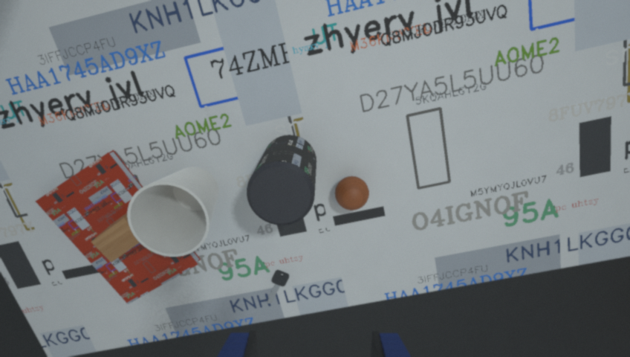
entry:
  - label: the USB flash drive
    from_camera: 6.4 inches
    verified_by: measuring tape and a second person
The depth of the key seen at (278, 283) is 21.5 inches.
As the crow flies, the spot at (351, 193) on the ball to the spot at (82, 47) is 13.9 inches.
